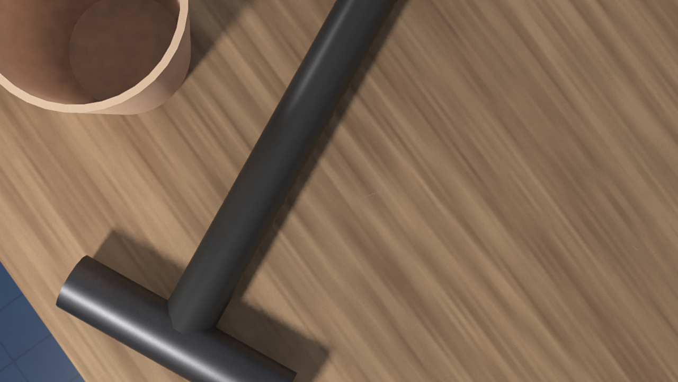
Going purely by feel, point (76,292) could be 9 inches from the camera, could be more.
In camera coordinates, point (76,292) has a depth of 20 inches.
